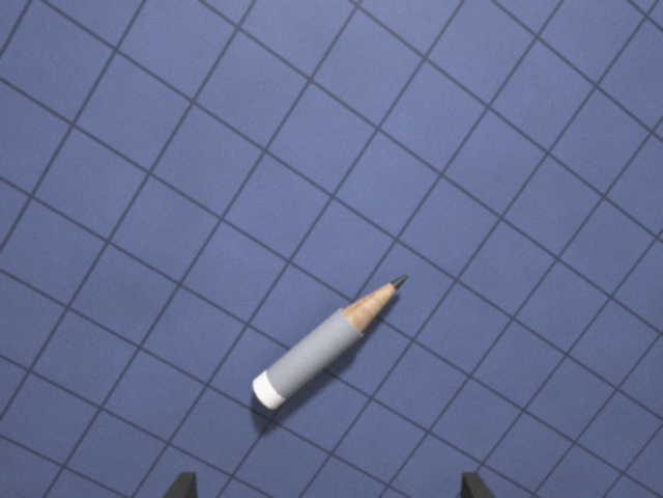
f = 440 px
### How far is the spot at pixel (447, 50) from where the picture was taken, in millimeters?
approx. 205mm

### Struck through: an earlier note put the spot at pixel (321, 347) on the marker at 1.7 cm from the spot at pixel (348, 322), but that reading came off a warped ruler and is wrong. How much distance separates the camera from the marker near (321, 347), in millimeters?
approx. 209mm

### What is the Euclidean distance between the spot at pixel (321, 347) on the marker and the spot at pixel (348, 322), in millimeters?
approx. 18mm

